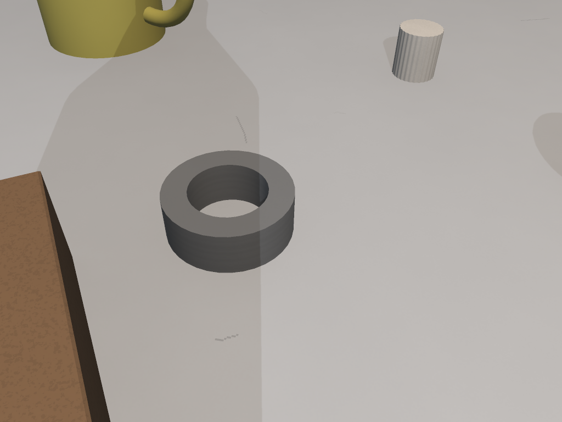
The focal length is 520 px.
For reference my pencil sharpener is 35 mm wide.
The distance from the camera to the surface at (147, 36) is 334 mm.
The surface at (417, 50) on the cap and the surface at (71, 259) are 216 mm apart.
